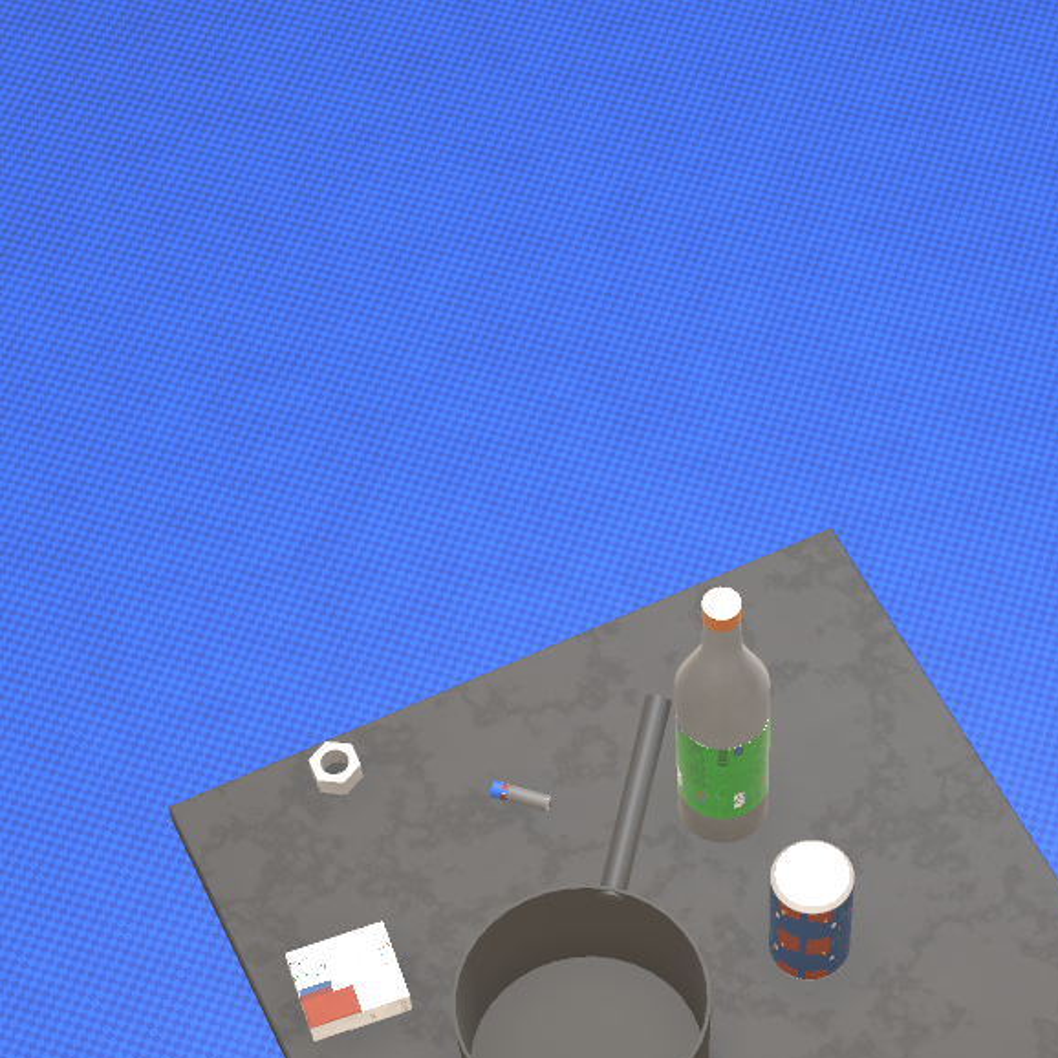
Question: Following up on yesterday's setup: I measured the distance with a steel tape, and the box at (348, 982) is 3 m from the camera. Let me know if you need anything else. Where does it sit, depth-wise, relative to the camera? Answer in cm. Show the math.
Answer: Distance ~ 300.0 cm (as stated)
There's nothing to calculate: the depth is 300.0 cm.
